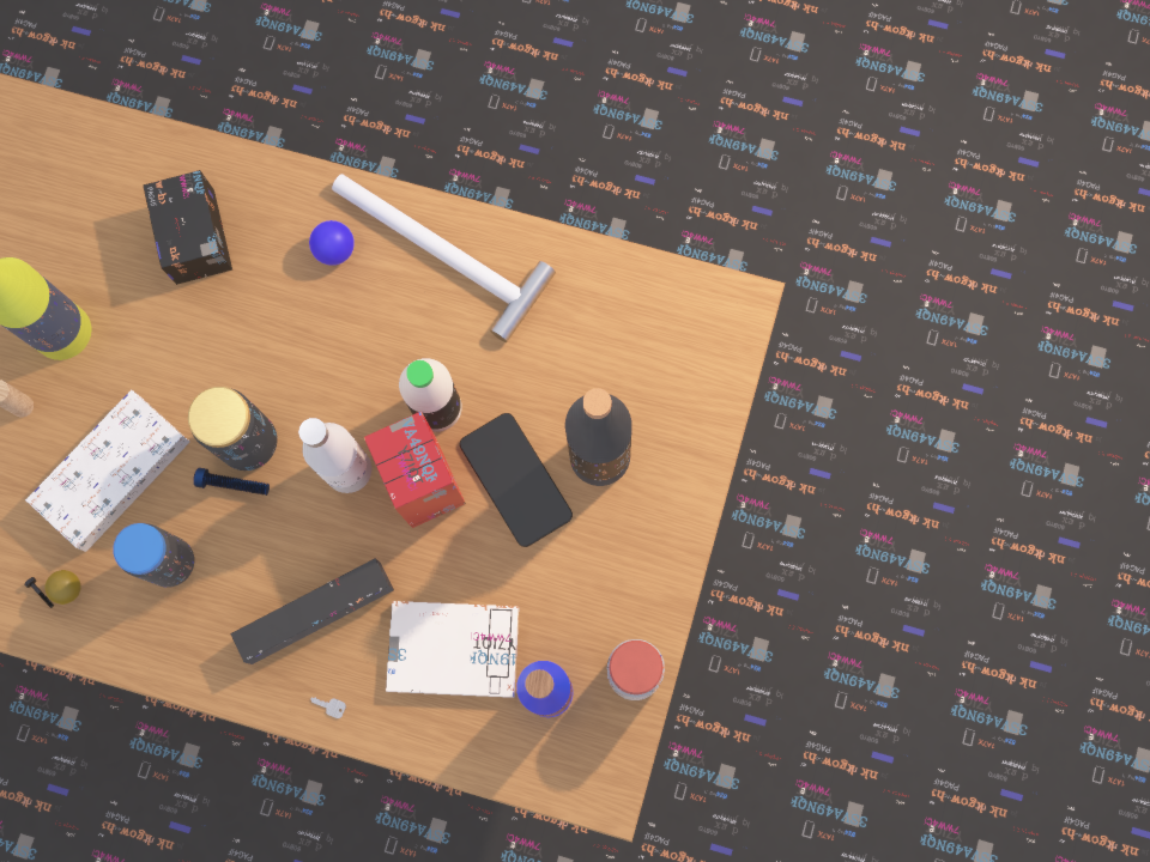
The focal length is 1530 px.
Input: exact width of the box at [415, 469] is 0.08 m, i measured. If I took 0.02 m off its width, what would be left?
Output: 0.06 m
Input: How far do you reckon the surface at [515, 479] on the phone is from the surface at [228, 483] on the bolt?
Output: 0.38 m
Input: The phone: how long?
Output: 0.17 m
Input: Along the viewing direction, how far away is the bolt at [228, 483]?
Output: 2.05 m
